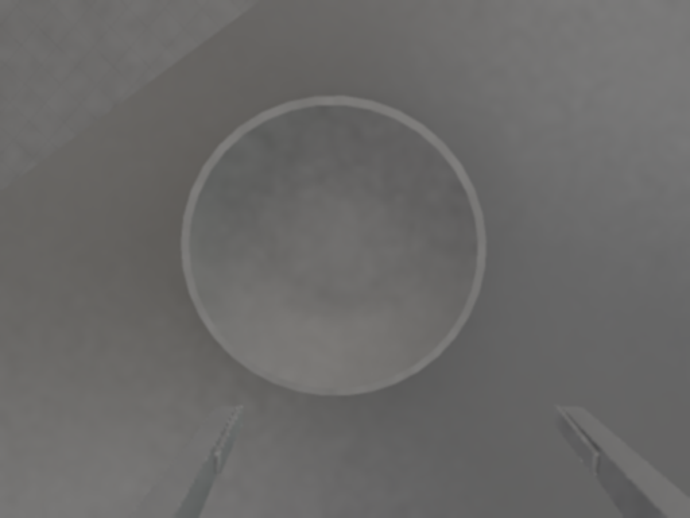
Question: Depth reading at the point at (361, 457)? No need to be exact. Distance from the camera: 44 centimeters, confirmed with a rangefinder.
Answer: 44 centimeters

